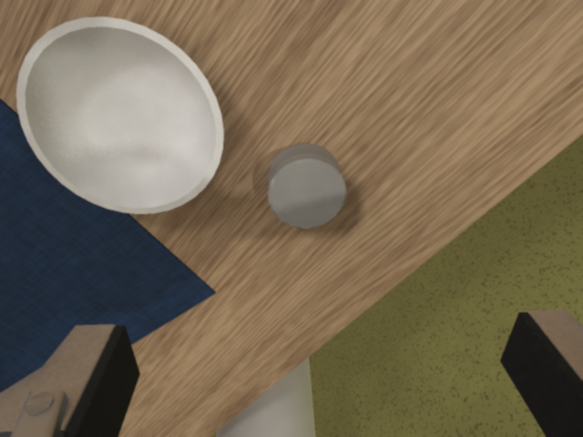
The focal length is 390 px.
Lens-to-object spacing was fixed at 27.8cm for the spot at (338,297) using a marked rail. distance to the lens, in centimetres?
27.8cm
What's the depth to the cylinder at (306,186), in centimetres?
Around 20.3cm
